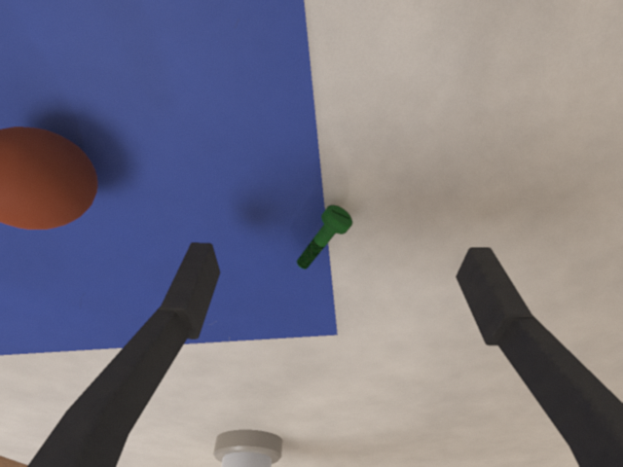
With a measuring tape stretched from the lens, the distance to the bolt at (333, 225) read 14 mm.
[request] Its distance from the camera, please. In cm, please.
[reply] 14 mm can't be right. It looks like about 14.4 cm.
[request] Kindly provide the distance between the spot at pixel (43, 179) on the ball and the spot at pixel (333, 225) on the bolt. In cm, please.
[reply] 11.2 cm
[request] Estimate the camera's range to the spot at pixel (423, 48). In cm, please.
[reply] 10.9 cm
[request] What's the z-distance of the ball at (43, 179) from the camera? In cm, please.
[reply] 10.7 cm
